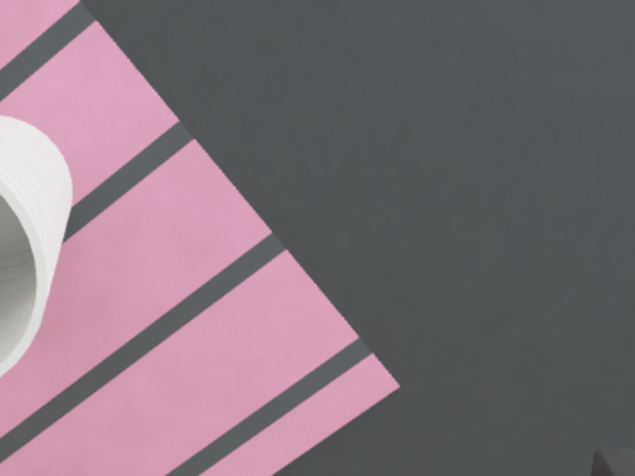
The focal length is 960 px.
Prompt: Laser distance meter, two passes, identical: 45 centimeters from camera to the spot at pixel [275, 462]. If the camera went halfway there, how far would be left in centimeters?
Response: 22.5 centimeters

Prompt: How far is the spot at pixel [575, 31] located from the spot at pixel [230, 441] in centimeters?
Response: 23.5 centimeters

